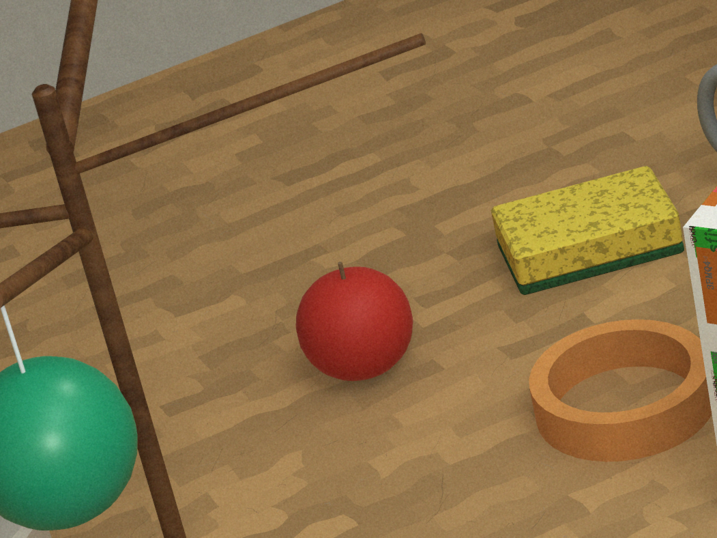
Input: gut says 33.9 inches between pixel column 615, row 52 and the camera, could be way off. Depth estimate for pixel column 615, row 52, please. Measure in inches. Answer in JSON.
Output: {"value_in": 67.3}
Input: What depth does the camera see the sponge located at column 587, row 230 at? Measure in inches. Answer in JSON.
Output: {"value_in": 57.8}
